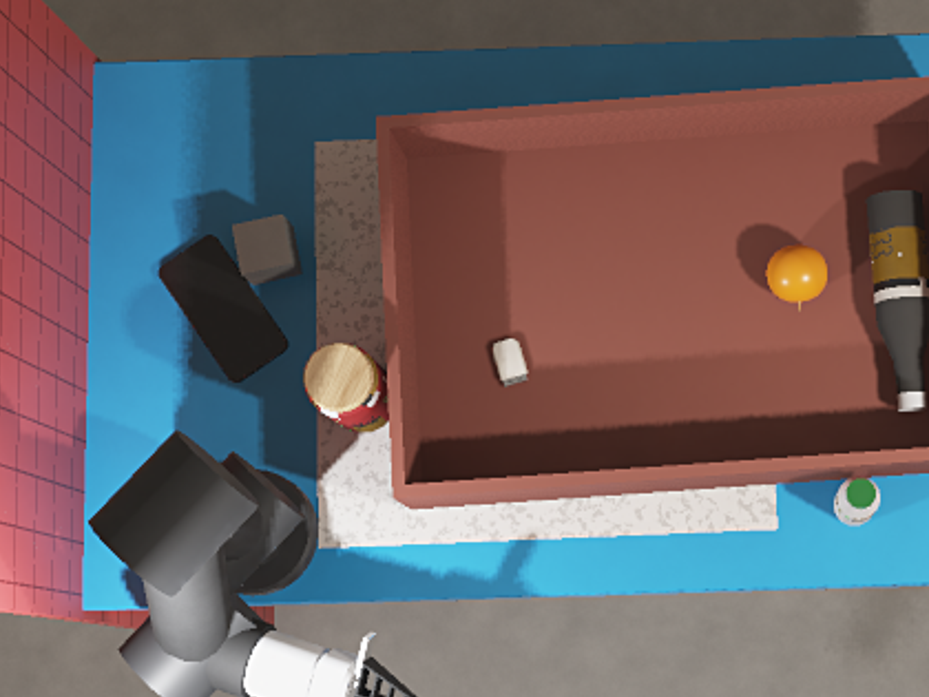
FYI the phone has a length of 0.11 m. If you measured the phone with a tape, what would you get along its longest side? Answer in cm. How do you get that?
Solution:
Real size ~ 11.0 cm (from the question)
There's nothing to calculate: the length is 11.0 cm.
